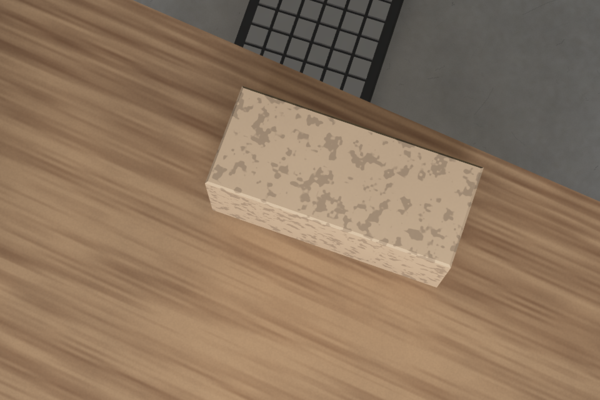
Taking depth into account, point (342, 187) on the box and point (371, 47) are 690mm apart.
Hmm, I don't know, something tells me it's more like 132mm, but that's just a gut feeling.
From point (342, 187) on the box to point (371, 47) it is 690mm.
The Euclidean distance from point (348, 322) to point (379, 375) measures 21mm.
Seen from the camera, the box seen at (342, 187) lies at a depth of 400mm.
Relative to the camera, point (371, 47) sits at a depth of 1076mm.
